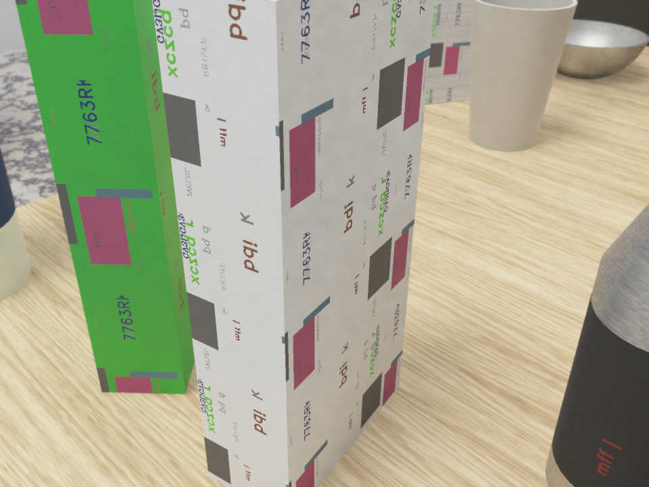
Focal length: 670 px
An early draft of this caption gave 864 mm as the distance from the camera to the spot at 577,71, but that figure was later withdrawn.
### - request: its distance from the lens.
It's about 695 mm away.

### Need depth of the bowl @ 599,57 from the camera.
Maybe 671 mm.

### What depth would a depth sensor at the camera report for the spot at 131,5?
I'd say 217 mm.

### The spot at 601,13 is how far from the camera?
Close to 853 mm.

